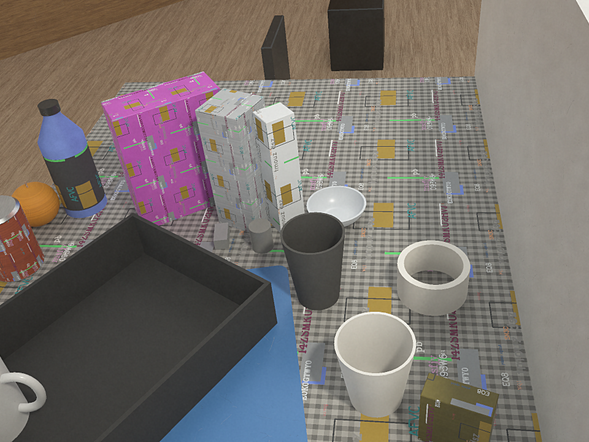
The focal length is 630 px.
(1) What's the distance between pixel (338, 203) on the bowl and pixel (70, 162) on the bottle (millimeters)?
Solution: Around 419 mm
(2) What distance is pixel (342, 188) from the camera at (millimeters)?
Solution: Around 993 mm
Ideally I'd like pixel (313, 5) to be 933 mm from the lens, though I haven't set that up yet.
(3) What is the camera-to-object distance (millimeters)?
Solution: Around 3722 mm
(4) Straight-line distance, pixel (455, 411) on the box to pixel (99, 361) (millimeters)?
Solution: Around 441 mm
